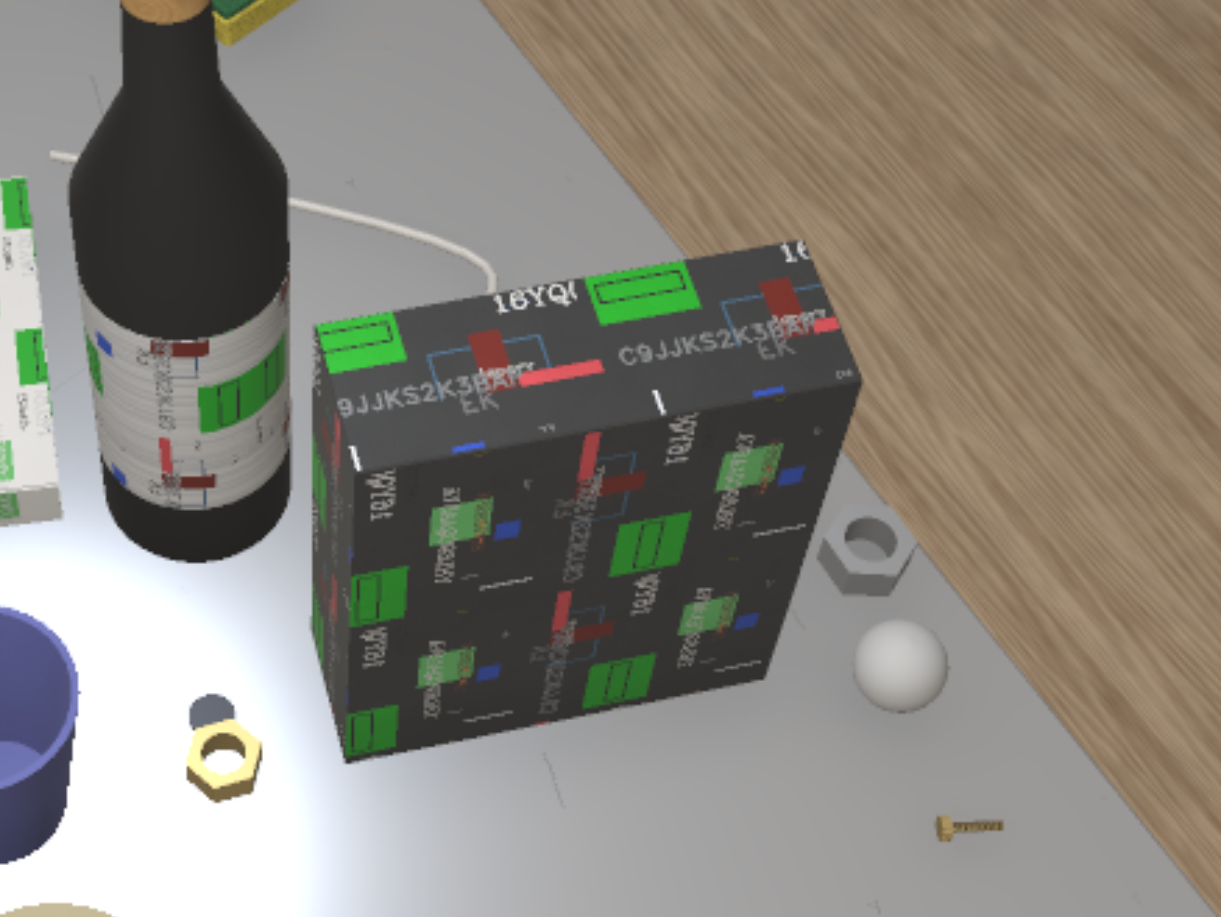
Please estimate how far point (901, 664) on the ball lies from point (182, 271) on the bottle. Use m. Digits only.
0.313
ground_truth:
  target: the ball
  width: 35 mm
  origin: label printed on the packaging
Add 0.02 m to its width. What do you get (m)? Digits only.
0.055
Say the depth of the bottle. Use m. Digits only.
0.84
